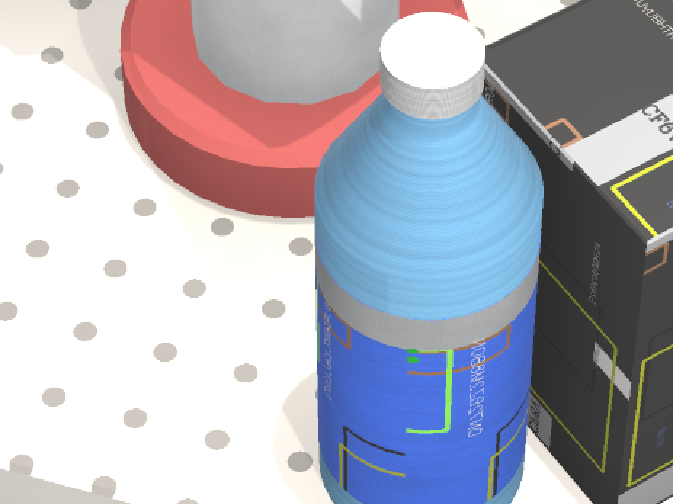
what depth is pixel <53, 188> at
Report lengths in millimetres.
1102 mm

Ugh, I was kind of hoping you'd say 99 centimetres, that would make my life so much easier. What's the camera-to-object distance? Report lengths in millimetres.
1102 mm

